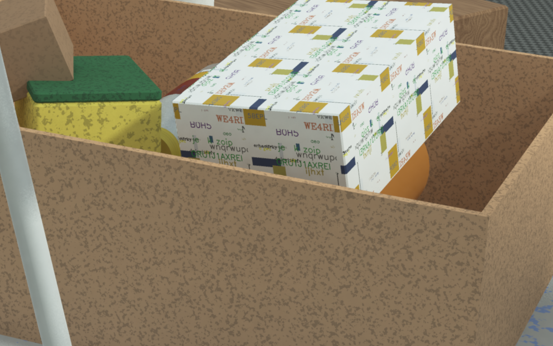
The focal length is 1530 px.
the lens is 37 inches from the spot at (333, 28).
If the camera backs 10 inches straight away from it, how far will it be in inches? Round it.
That would be 47 inches.

